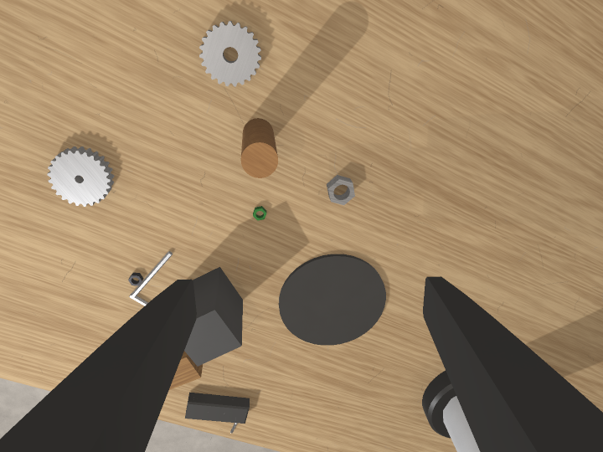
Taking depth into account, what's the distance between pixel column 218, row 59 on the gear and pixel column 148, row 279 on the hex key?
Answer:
About 18.4 cm.
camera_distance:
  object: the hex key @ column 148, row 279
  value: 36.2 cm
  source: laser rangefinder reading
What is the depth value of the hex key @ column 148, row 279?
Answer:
36.2 cm.
